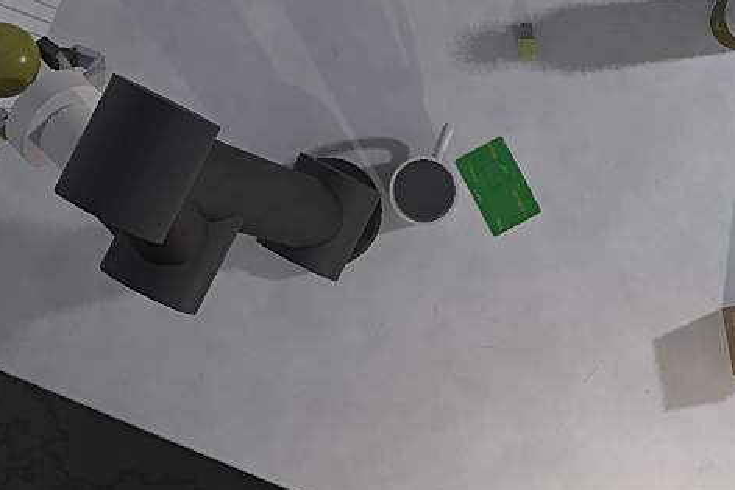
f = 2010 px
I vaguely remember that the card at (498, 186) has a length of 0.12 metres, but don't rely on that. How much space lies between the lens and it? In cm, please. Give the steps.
Physical size ~ 8.4 cm
Edge pixels: (478, 149), (518, 224)
Size in pixels = sqrt((518 - 478)**2 + (224 - 149)**2) = 85 px
Distance = focal length * physical size / size in pixels = 2010 * 8.4 / 85 = 198.6 cm
